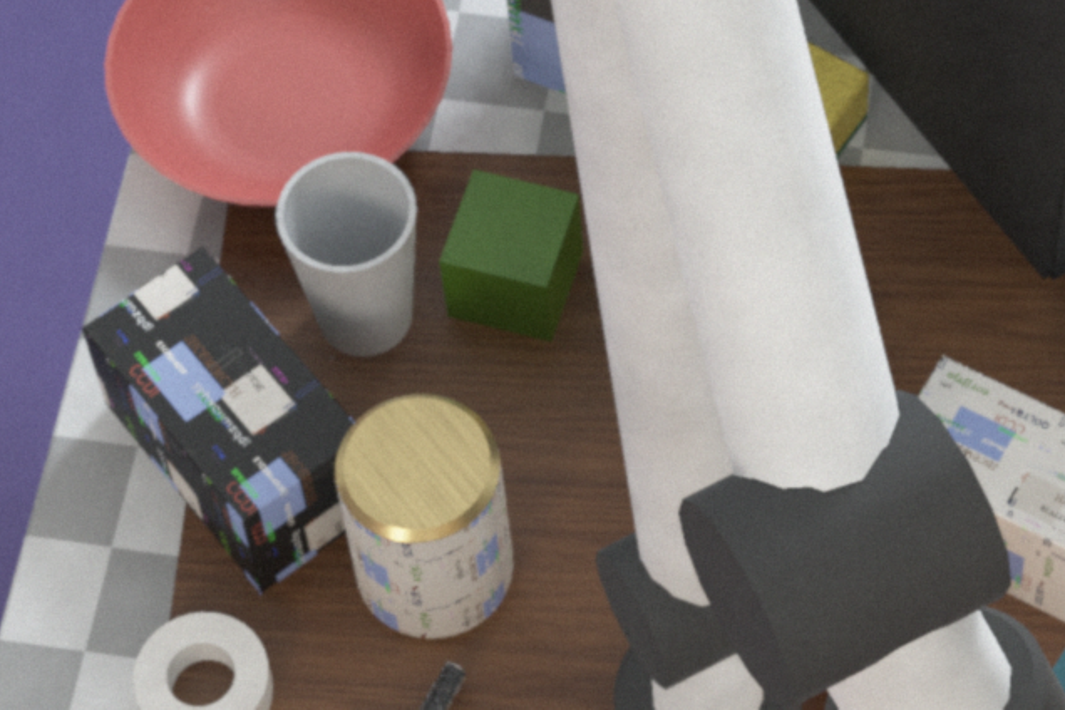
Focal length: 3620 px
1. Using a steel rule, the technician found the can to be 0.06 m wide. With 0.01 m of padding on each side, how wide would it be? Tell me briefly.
It works out to 0.08 m.
